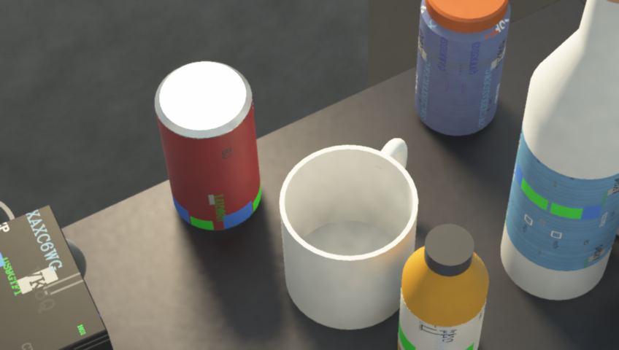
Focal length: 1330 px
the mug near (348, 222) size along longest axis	12.9 cm
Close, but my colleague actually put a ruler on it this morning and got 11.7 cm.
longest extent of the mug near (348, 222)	11.7 cm
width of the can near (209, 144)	5.8 cm
